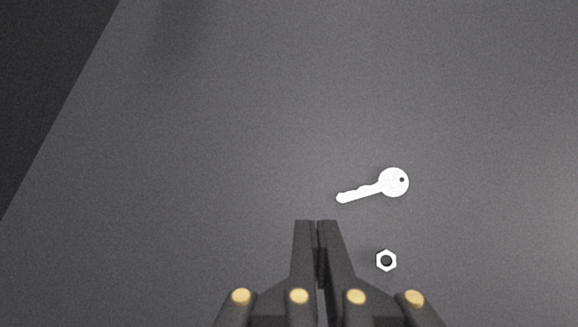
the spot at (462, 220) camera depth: 22 centimetres
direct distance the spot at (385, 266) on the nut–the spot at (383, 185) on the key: 6 centimetres
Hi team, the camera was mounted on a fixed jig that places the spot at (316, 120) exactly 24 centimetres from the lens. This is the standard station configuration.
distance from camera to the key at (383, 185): 22 centimetres
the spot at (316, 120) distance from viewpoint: 24 centimetres
